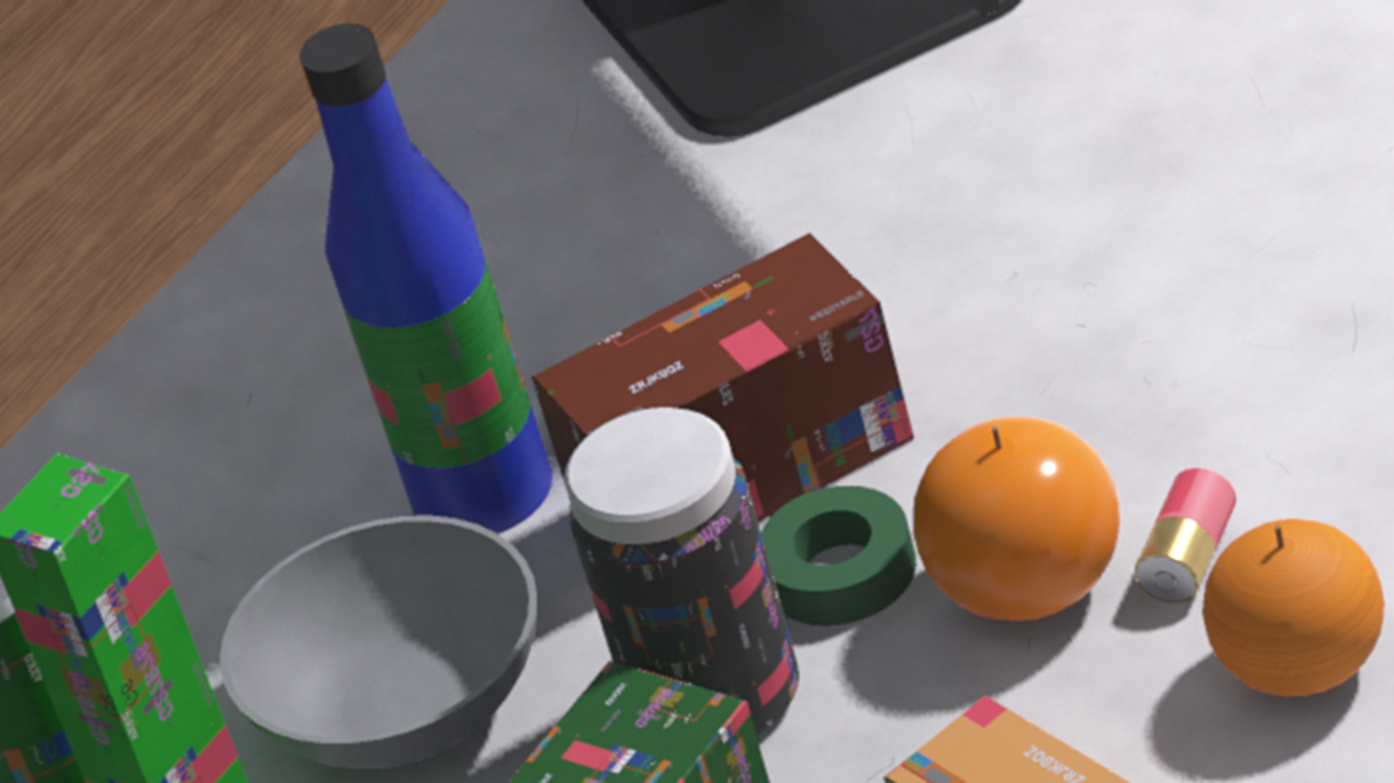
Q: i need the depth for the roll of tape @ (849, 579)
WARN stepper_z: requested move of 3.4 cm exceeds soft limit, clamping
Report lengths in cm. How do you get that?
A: Actual size ≈ 5.6 cm
Opposite edges: (772, 573), (910, 535)
Size in pixels = √((910 - 772)² + (573 - 535)²) = 143 px
Focal length ≈ 5410 px
Depth = focal length · actual size / size in pixels = 5410 · 5.6 / 143 = 211.9 cm
